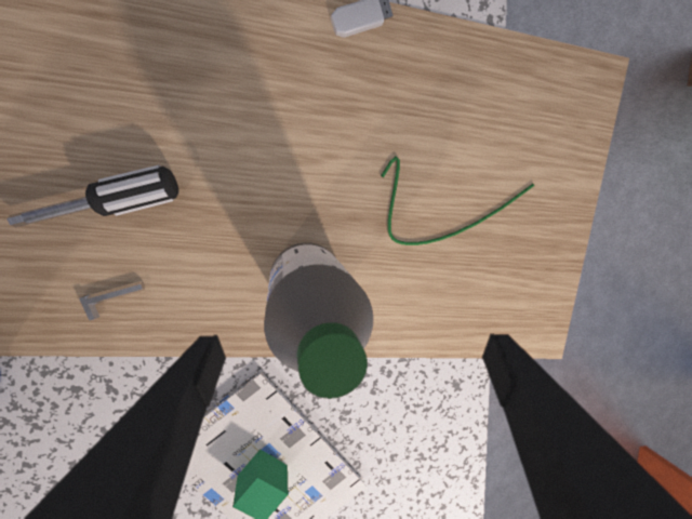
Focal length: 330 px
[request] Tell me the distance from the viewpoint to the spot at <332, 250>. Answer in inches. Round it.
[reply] 12 inches
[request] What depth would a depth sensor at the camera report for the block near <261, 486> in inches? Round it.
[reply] 11 inches
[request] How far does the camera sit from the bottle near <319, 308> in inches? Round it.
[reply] 6 inches
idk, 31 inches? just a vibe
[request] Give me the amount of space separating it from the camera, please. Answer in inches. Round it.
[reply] 6 inches
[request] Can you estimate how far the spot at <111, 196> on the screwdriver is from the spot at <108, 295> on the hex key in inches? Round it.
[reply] 3 inches
